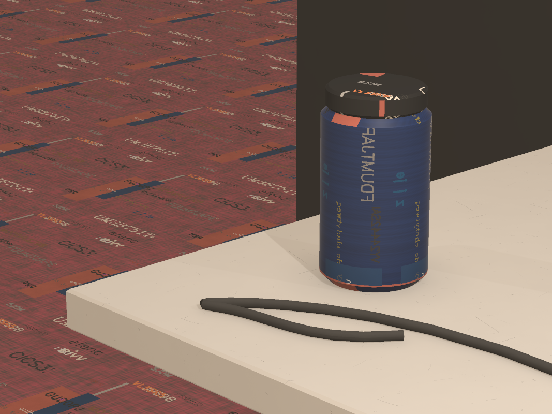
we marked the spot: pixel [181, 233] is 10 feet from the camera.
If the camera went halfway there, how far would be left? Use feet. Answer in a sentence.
It works out to 5 feet.
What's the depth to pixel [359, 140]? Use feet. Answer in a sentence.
Pixel [359, 140] is at a depth of 3.5 feet.
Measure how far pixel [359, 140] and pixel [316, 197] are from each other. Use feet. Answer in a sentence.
A straight line from pixel [359, 140] to pixel [316, 197] would be 5 feet long.
